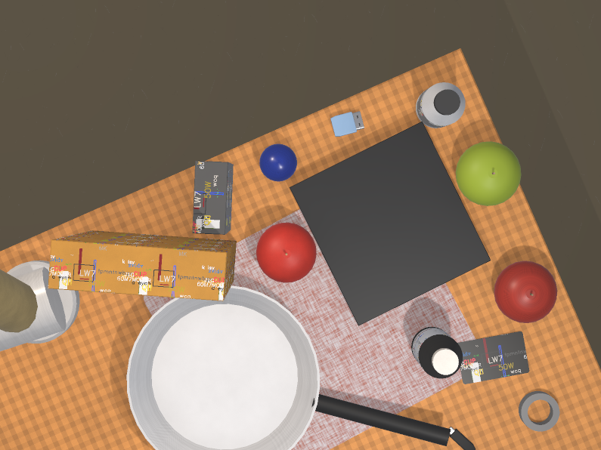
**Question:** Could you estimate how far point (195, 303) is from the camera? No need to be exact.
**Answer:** 1.7 m

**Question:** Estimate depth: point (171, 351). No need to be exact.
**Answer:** 1.7 m

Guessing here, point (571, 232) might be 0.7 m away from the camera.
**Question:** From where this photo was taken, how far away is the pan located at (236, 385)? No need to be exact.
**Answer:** 1.7 m

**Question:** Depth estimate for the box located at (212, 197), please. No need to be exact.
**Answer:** 1.6 m

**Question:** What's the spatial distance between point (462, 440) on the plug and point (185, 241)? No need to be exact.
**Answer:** 0.4 m

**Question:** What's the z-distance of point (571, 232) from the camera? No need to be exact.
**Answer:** 2.7 m

